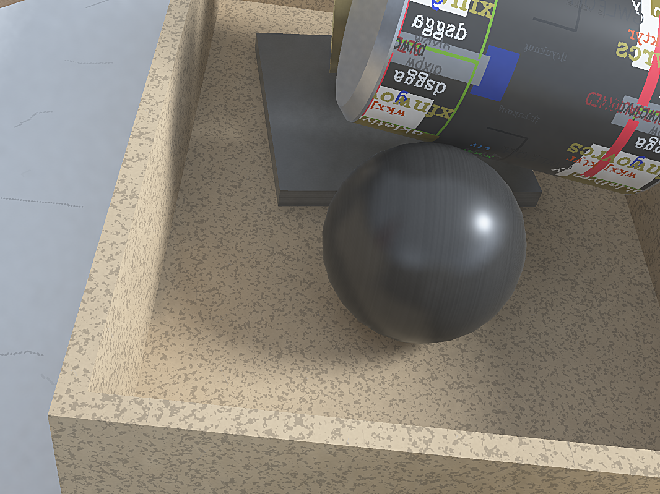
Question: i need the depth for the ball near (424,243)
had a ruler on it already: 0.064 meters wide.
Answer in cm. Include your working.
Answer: True size = 6.4 cm (given)
Edge pixels: (322, 255), (524, 230)
Size in pixels = sqrt((524 - 322)^2 + (255 - 230)^2) = 204 px
Focal length ≈ 860 px
Depth = focal length * true size / size in pixels = 860 * 6.4 / 204 = 27.0 cm
